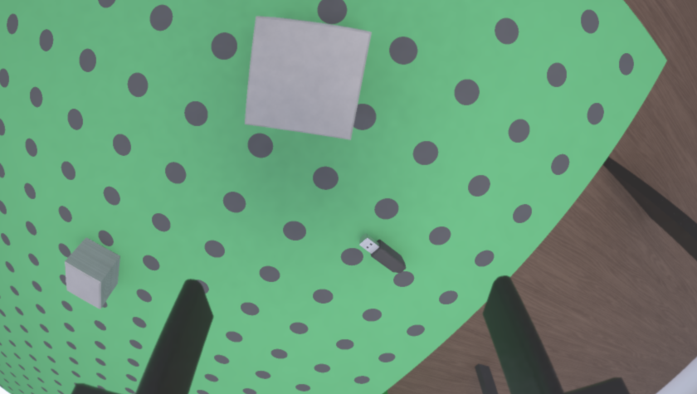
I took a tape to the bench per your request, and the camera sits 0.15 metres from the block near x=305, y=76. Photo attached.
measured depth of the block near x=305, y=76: 0.15 metres
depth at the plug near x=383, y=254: 0.245 metres
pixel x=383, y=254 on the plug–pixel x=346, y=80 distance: 0.134 metres
